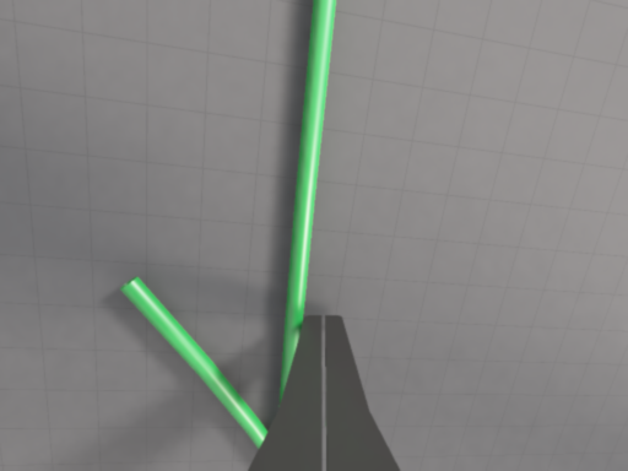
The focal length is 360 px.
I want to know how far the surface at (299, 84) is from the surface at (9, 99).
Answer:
approx. 2.8in
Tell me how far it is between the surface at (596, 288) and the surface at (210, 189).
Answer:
approx. 5.4in
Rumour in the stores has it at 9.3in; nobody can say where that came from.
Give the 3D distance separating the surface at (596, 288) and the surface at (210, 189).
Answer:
approx. 5.4in
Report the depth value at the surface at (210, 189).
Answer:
approx. 3.9in
